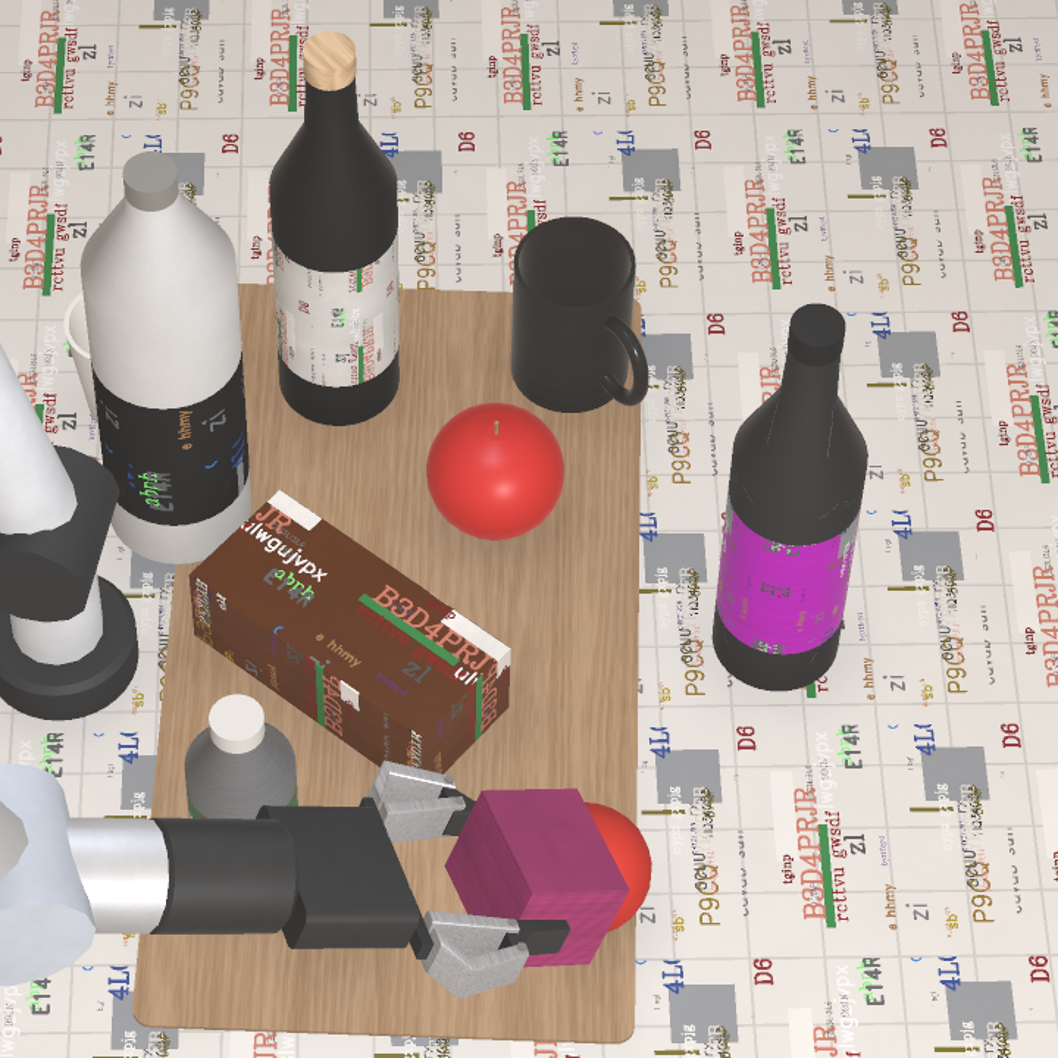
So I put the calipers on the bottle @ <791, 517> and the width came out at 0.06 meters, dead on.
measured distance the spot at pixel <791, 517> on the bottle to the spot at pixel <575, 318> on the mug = 0.2 meters
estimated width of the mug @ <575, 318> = 0.06 meters
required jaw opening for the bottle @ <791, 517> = 0.06 meters
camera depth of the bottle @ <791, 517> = 1.69 meters
